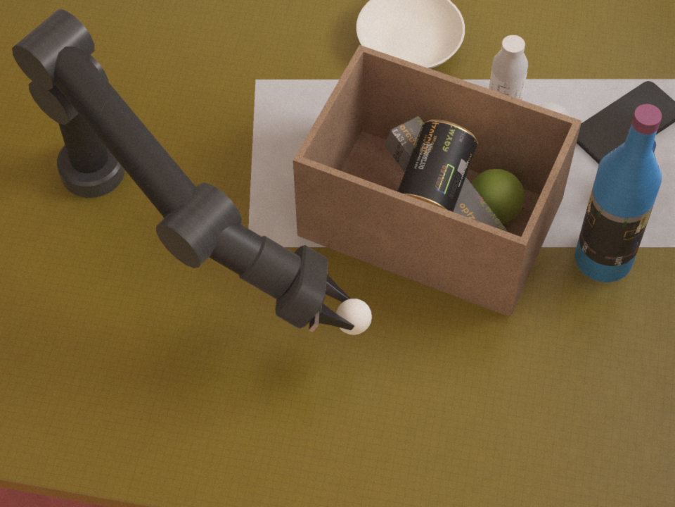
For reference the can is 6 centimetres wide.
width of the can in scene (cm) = 6
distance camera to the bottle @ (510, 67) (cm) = 147
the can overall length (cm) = 9
